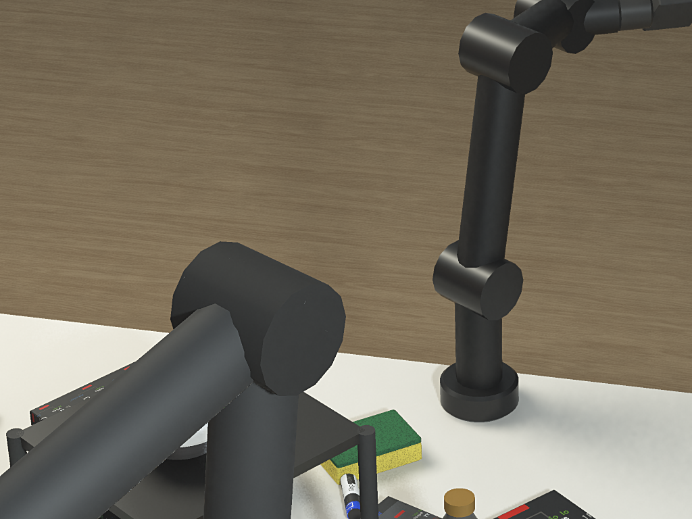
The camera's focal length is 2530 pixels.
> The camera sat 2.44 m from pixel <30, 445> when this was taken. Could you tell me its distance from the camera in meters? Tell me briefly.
2.44 m, as you mentioned.
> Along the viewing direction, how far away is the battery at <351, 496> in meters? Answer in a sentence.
It's 2.73 m away.
